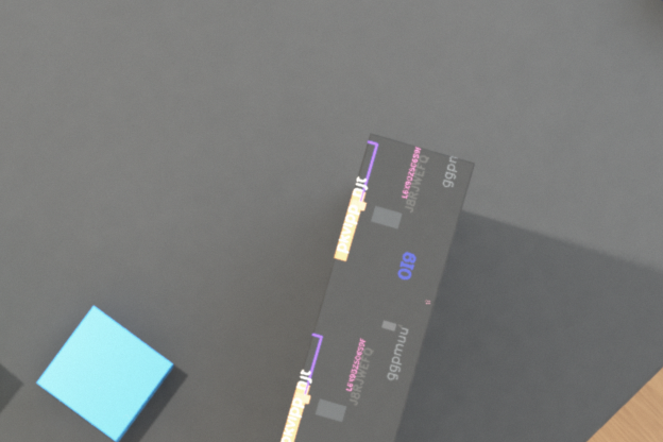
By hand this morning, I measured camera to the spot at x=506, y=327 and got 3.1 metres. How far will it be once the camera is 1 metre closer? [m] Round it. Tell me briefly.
That would be 2.1 metres.
